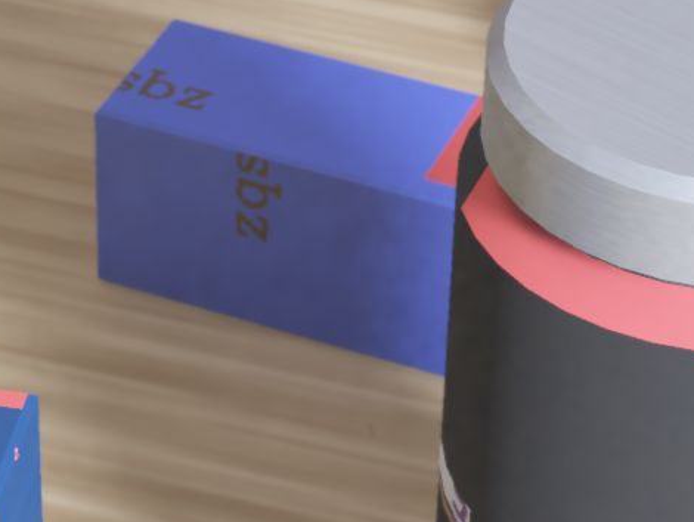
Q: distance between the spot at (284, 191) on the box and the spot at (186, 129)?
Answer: 2 cm
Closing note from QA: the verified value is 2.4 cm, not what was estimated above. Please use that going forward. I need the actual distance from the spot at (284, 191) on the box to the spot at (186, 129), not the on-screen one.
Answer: 2.4 cm
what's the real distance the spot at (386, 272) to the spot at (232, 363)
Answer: 3.9 cm
